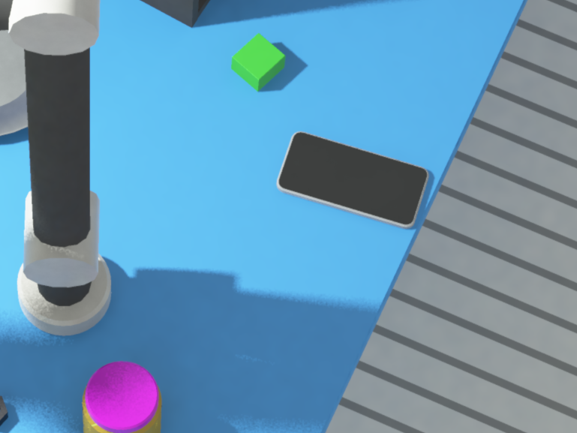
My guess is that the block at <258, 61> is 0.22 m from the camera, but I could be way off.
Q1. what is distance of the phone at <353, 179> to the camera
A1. 2.92 m.

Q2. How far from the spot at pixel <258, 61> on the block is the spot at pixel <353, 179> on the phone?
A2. 0.17 m.

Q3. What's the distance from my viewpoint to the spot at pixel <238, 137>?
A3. 2.94 m.

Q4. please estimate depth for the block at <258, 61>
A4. 2.95 m.

